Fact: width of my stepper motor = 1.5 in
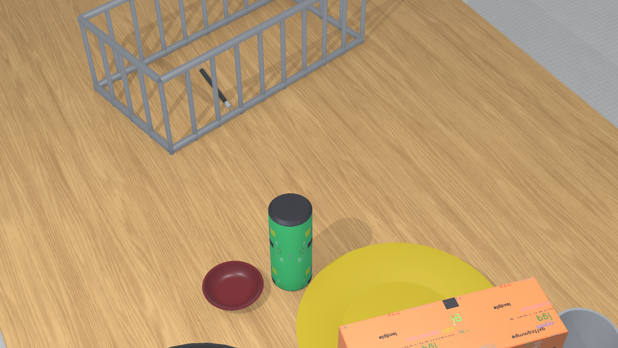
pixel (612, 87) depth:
97.8 in
